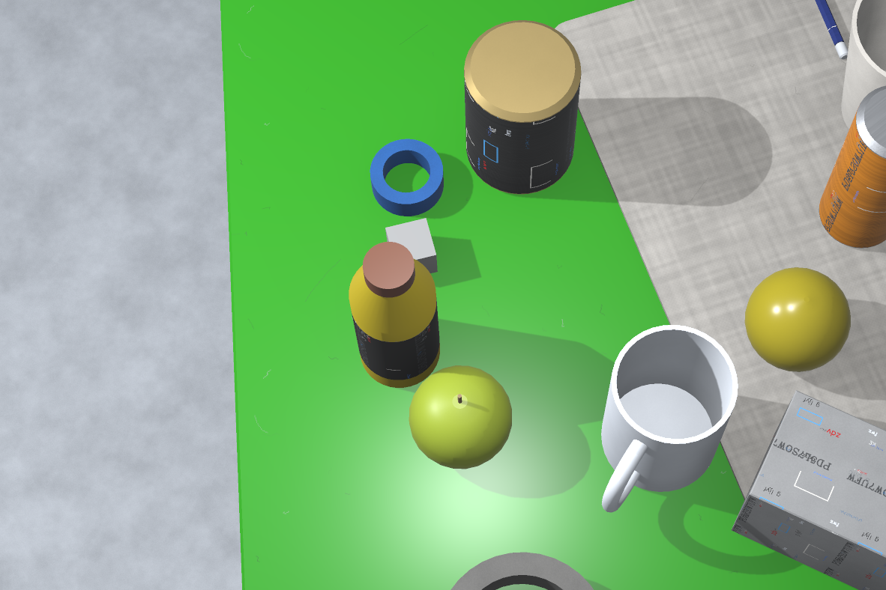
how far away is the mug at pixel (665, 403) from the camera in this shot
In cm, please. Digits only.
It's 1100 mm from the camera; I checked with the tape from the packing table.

110

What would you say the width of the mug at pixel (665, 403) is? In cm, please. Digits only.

7.3

